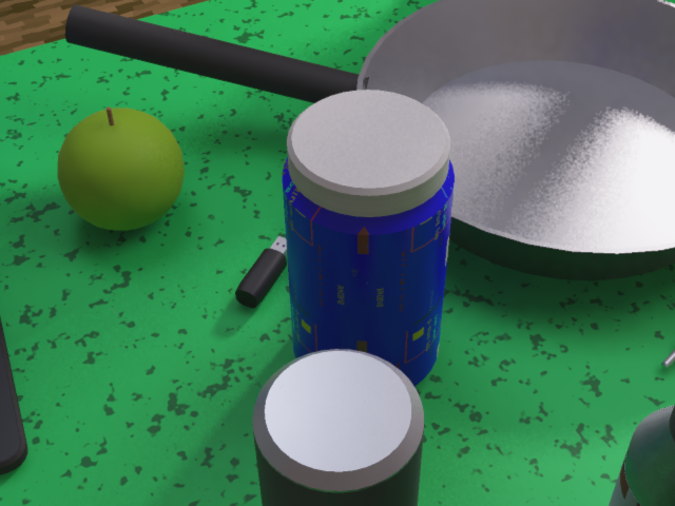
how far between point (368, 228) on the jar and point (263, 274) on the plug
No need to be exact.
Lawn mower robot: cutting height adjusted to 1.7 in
5 in.
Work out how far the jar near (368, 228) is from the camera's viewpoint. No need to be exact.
16 in.
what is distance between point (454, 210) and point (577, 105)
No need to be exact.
5 in.
